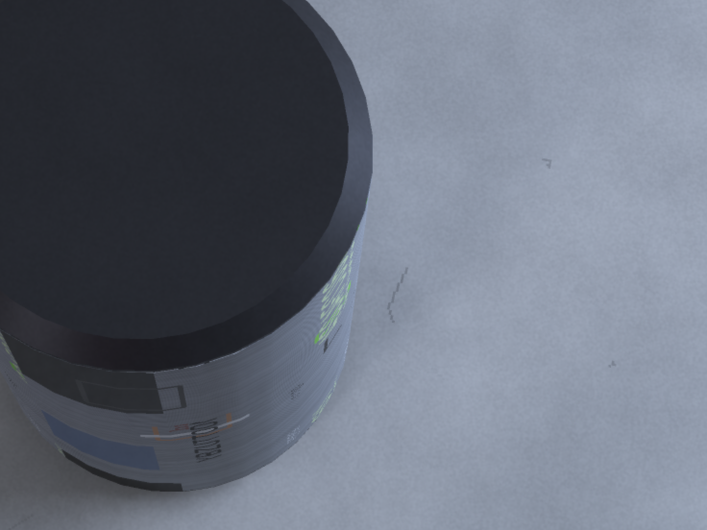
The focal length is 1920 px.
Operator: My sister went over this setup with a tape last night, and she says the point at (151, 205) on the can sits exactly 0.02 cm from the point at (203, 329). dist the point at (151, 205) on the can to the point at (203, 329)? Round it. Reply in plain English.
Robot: I think there's been a mix-up: it looks like 0.02 m, not 0.02 cm.
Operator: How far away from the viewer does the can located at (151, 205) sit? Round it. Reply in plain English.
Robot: I'd say 0.3 m.
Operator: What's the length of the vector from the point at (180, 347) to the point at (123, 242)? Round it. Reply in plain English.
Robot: Close to 0.02 m.
